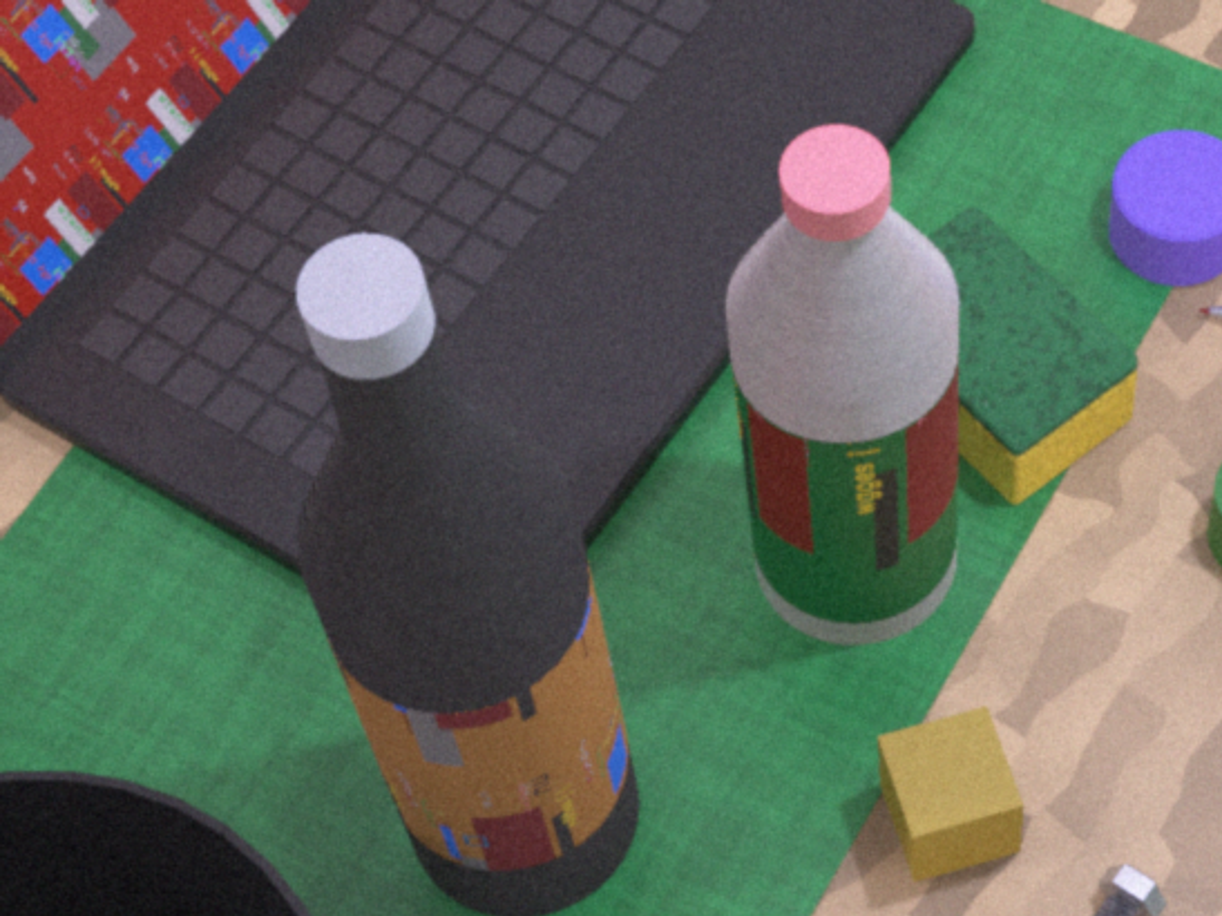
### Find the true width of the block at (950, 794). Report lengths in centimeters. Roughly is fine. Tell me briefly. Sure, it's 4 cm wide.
4 cm wide.

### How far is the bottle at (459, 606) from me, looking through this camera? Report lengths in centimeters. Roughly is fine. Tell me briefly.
74 cm from the camera.

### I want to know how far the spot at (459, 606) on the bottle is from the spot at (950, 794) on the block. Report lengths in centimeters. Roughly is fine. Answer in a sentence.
It comes to 21 cm.

